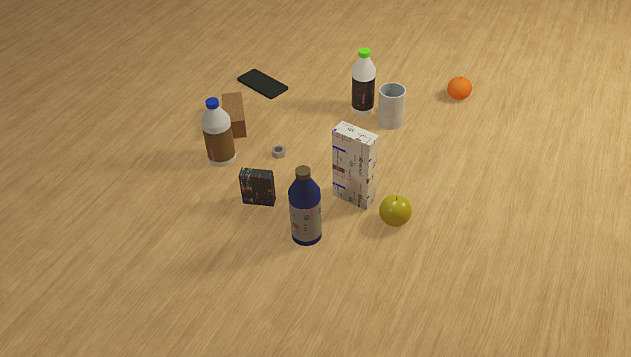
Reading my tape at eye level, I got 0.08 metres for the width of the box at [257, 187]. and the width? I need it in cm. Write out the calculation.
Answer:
Actual span = 8.0 cm (your figure)
Answer: 8.0 cm
